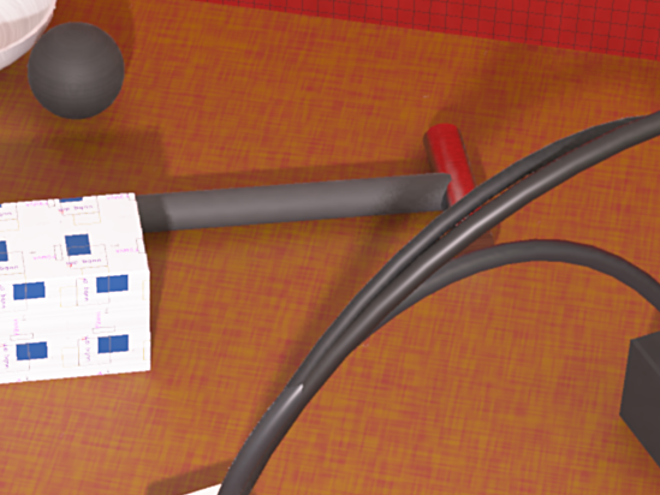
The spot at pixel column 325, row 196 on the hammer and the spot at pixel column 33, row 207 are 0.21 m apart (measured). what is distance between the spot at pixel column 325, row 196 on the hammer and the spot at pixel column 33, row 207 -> No need to estimate: it's 0.21 m.
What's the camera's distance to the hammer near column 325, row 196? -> It's 1.8 m away.
